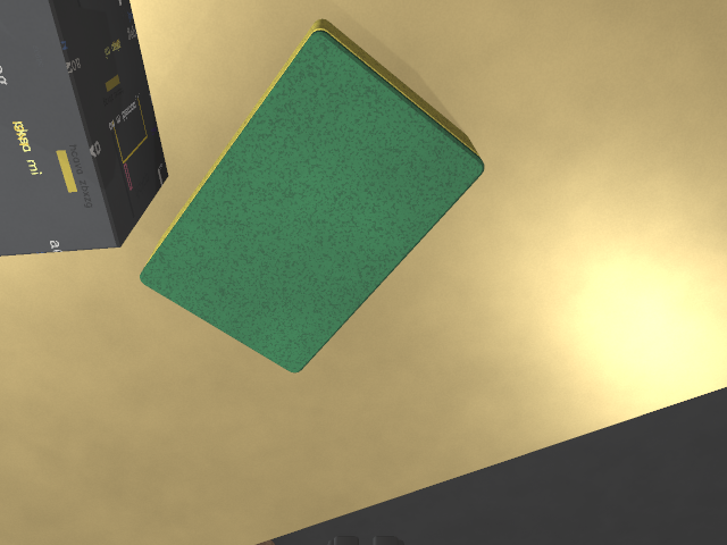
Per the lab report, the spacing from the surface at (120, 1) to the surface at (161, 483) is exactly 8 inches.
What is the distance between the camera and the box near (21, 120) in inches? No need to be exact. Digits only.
6
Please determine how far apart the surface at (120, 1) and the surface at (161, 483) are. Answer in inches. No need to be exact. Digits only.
8
